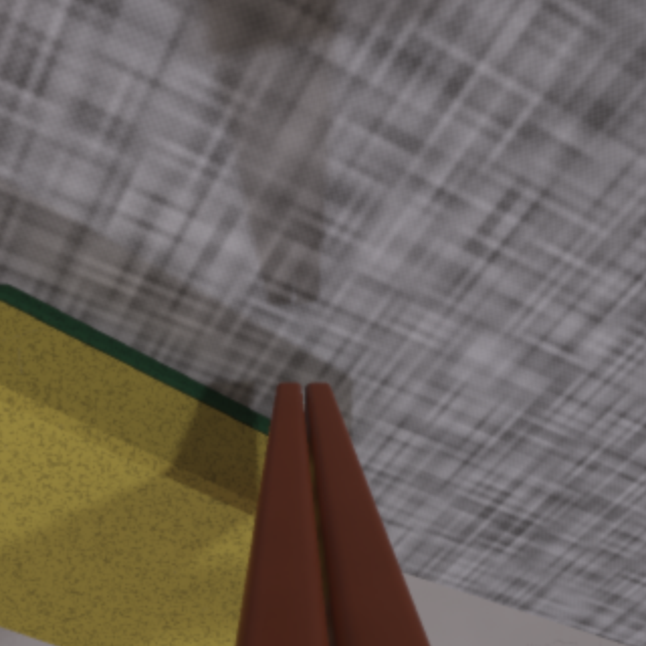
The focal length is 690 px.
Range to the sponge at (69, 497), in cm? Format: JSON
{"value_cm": 15.2}
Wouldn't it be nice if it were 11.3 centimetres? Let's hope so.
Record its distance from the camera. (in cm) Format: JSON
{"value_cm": 15.2}
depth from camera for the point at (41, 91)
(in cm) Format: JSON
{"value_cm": 13.1}
